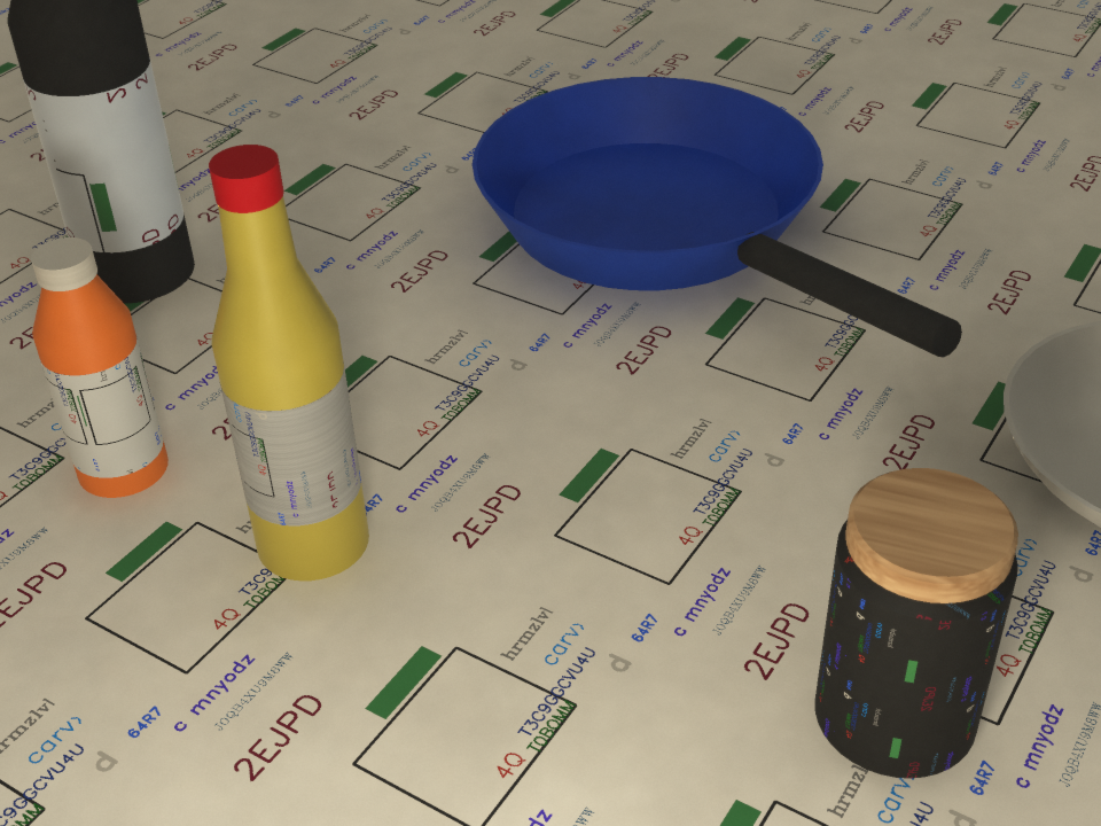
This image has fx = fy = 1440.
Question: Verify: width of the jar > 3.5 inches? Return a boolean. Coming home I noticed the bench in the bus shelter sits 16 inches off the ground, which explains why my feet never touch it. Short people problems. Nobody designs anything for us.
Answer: false

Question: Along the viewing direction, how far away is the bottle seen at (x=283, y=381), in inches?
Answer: 26.3 inches

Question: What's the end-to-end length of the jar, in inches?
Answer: 5.5 inches

